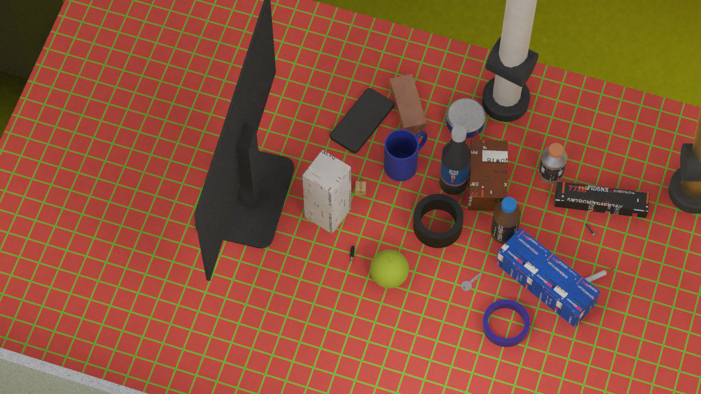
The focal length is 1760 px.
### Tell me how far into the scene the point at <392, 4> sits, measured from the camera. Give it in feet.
Along the camera's viewing axis, the point at <392, 4> is 15.8 feet out.

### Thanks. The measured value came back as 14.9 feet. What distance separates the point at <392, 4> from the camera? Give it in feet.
The camera is separated from the point at <392, 4> by 14.9 feet.

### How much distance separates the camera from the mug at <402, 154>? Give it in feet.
The mug at <402, 154> has a depth from the camera of 11.7 feet.

